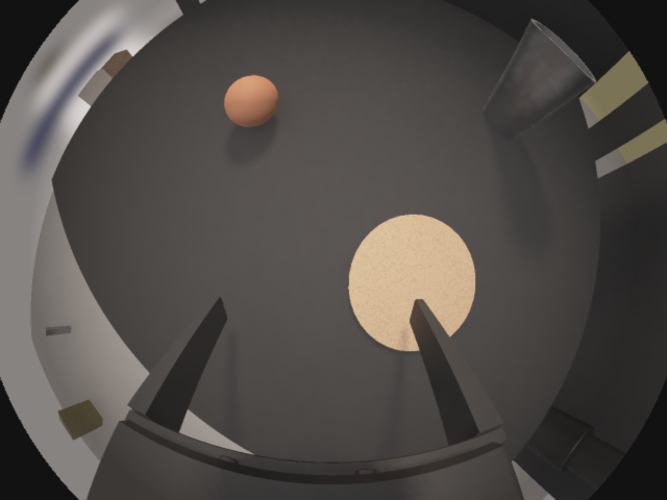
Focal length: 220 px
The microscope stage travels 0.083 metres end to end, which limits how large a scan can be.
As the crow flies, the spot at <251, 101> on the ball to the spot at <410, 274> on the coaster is 0.158 metres.
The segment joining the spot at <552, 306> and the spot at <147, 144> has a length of 0.442 metres.
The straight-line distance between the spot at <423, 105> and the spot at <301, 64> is 0.128 metres.
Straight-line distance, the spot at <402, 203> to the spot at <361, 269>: 0.054 metres.
